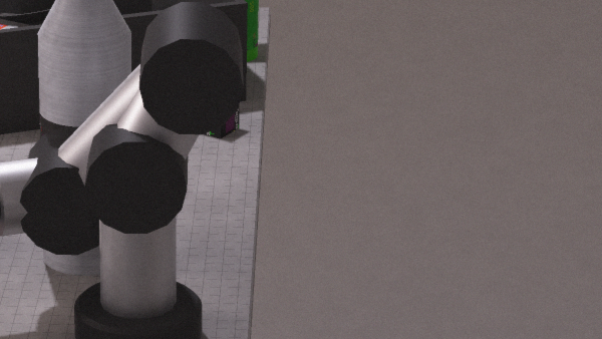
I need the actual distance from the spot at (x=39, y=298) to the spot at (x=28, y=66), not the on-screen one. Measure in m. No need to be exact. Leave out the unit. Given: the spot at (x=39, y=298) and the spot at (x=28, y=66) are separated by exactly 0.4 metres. 0.4
